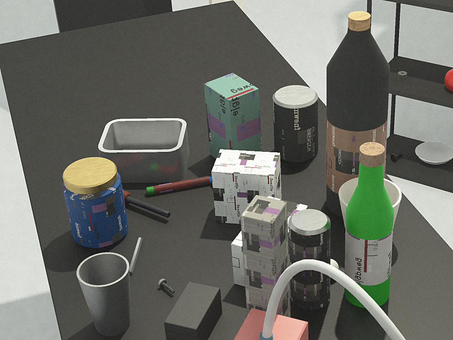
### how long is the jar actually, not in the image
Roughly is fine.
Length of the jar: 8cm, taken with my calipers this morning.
8cm.

